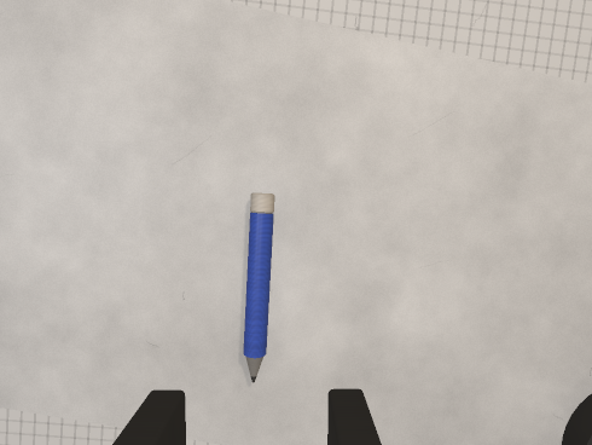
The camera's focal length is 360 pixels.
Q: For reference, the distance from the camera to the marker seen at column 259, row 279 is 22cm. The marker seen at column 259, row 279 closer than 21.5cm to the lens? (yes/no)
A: no
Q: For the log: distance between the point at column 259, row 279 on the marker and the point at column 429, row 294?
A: 11.3cm
